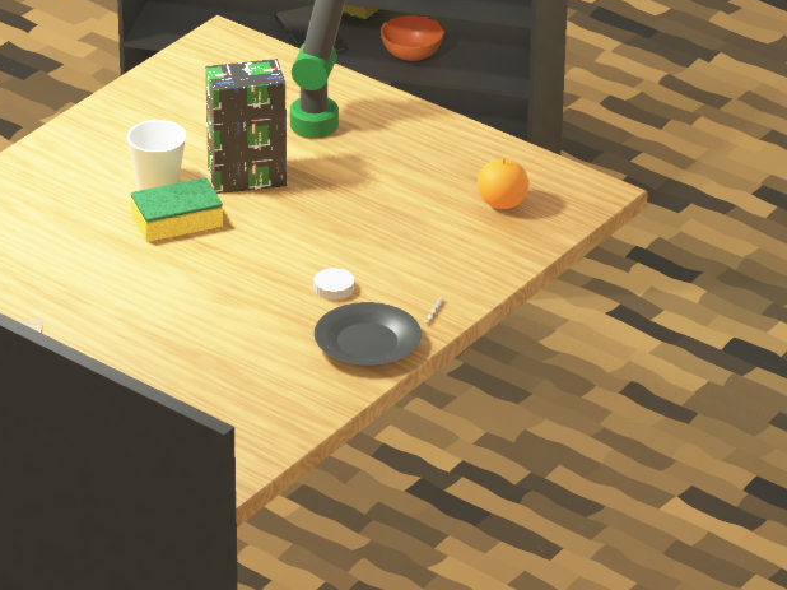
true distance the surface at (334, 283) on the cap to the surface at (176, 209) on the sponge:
0.26 m
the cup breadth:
0.07 m
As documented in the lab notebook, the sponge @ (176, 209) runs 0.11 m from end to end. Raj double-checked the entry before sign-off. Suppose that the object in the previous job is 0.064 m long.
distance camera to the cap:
4.36 m
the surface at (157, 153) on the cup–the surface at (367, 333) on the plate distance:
0.4 m
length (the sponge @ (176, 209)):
0.11 m
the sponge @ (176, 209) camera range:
4.46 m
